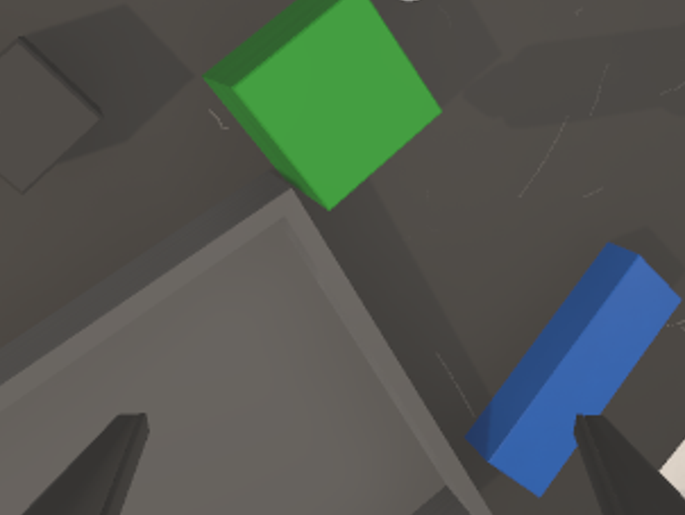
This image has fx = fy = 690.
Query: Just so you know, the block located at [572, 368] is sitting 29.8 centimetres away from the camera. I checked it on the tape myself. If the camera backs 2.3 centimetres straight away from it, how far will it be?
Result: It works out to 32.1 centimetres.
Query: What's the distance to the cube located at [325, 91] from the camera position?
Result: The camera is 19.2 centimetres from the cube located at [325, 91].
